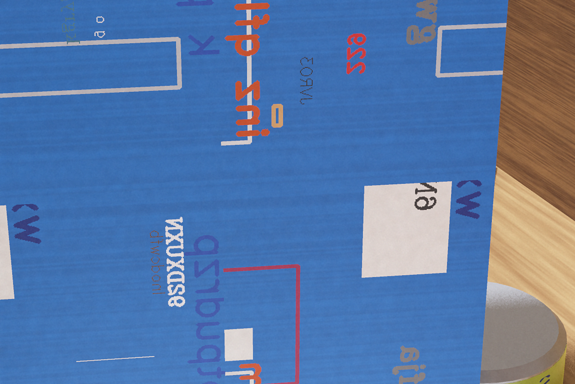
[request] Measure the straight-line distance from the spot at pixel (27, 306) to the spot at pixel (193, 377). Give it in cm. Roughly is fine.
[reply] Just about 7 centimetres.
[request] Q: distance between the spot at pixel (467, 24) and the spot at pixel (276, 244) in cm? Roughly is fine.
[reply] It comes to 11 centimetres.
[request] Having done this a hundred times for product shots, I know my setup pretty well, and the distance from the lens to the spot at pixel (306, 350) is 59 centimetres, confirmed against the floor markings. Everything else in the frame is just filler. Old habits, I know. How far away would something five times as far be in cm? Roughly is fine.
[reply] It works out to 295 centimetres.
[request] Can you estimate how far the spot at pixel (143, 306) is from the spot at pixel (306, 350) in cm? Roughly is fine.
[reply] 7 centimetres
